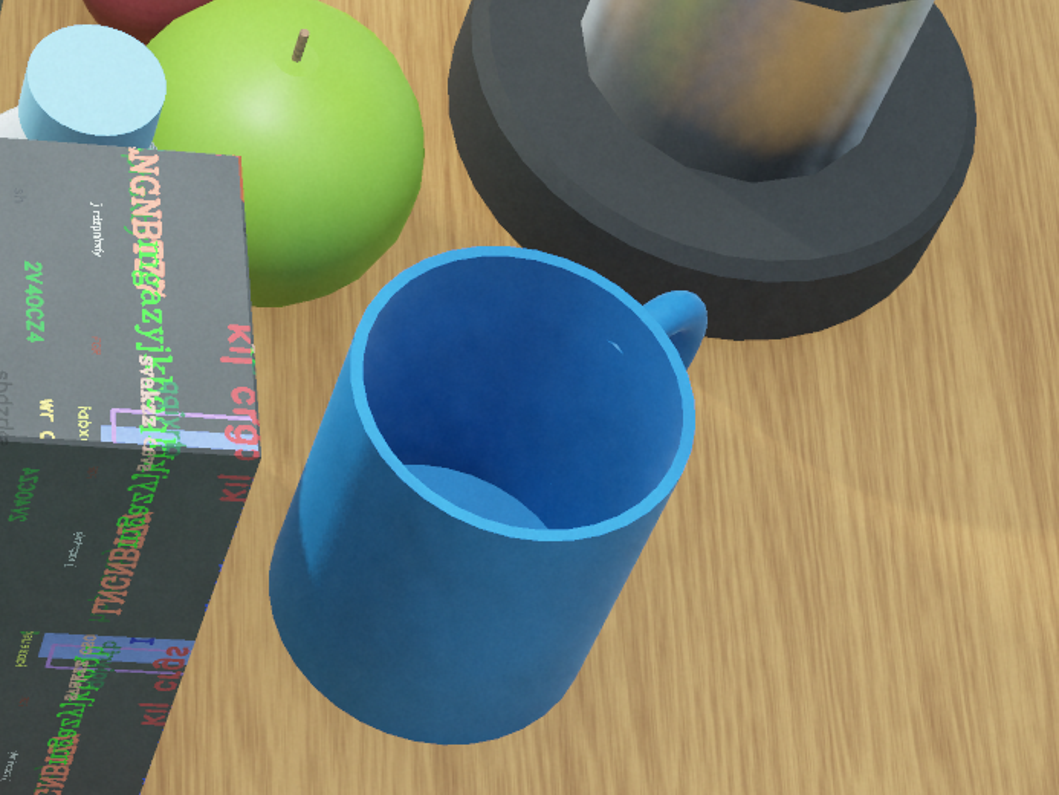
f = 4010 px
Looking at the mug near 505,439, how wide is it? ~0.081 m
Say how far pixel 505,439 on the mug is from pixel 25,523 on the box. ~0.247 m
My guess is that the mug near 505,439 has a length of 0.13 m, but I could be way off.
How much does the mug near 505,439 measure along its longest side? ~0.125 m
